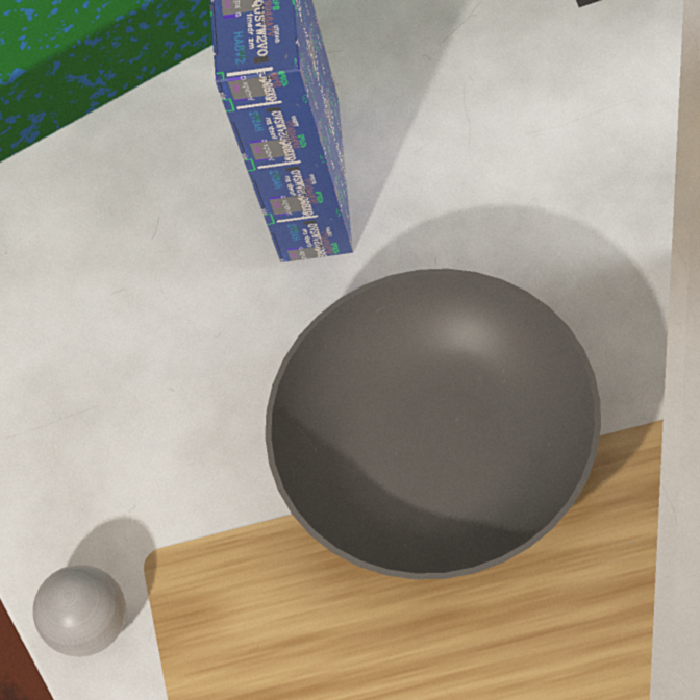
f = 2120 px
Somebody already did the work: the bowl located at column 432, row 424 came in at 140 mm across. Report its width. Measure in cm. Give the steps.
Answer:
Actual size = 14.0 cm (given)
Answer: 14.0 cm
